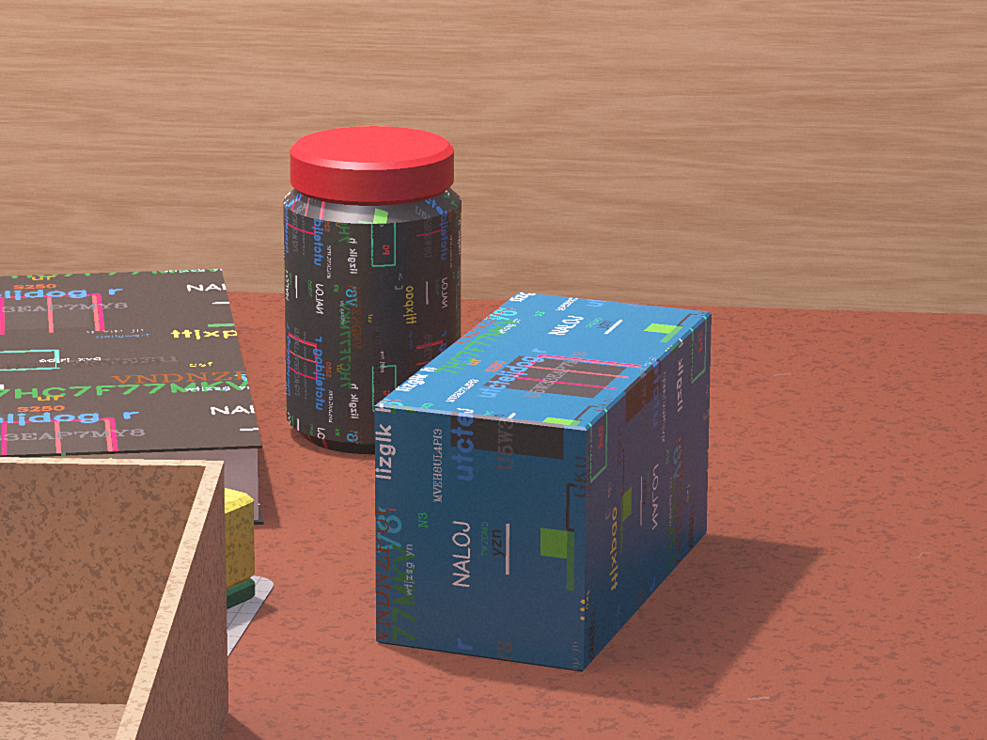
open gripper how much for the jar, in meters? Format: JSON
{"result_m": 0.06}
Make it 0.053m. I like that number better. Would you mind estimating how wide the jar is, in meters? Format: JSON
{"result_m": 0.06}
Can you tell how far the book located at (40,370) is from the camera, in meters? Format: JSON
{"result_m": 1.251}
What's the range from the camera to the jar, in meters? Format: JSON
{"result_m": 1.221}
